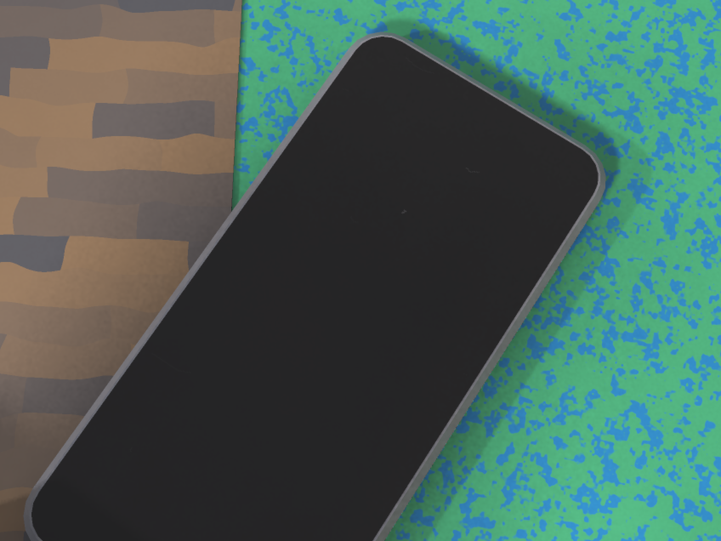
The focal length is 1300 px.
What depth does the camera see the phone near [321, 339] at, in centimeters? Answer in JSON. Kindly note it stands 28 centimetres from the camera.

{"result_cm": 28}

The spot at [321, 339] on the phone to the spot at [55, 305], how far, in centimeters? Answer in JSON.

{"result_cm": 6.1}

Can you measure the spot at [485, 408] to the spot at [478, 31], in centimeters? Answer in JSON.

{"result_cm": 9.1}

